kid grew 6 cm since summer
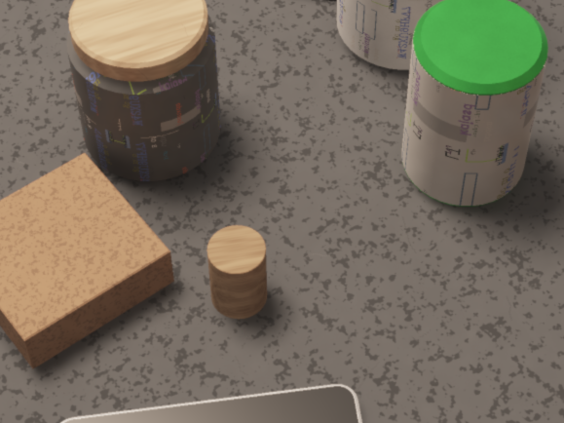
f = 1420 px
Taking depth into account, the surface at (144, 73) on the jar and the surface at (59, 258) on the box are 11.1 cm apart.
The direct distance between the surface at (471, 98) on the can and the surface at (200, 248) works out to 18.3 cm.
